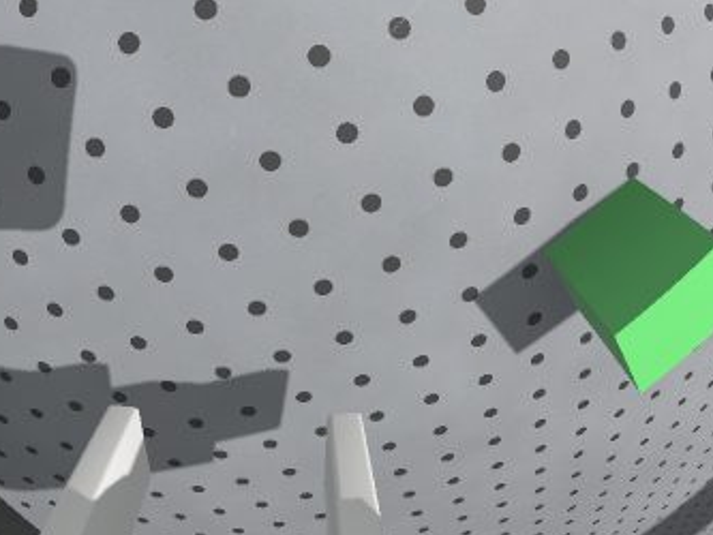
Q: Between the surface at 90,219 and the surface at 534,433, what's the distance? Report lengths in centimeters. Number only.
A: 16.2
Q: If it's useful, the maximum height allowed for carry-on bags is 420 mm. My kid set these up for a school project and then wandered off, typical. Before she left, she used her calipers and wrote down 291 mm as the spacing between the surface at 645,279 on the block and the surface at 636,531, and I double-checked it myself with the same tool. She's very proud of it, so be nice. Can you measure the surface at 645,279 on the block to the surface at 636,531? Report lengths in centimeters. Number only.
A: 29.1
